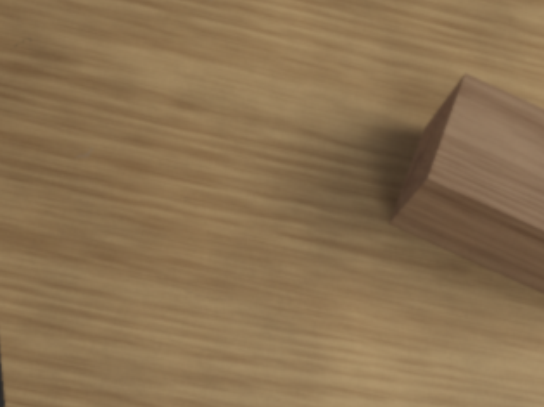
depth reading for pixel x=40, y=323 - 0.291 meters
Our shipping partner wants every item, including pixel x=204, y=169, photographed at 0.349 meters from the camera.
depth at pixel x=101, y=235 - 0.305 meters
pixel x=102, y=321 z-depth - 0.294 meters
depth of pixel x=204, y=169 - 0.32 meters
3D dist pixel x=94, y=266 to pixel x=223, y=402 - 0.065 meters
